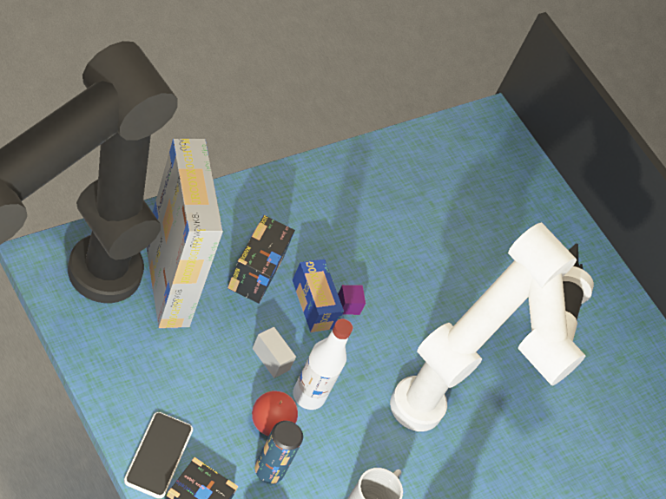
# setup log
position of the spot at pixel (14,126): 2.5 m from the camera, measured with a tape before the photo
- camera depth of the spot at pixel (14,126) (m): 2.5
